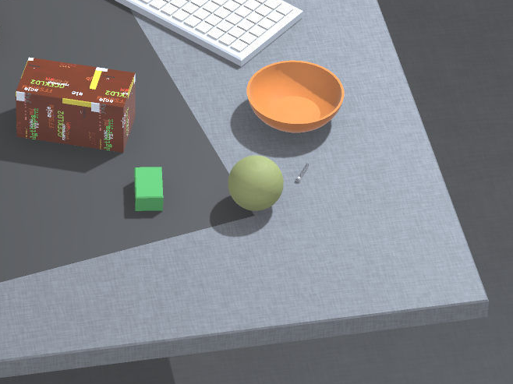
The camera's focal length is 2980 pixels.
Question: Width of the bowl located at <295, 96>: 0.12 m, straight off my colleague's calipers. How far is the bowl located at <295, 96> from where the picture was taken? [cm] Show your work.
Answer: Physical size = 12.0 cm (as stated)
Edge pixels: (248, 96), (343, 96)
Apparent size = 343 - 248 = 95 px
Distance from the camera = focal length * physical size / apparent size = 2980 * 12.0 / 95 = 376.4 cm
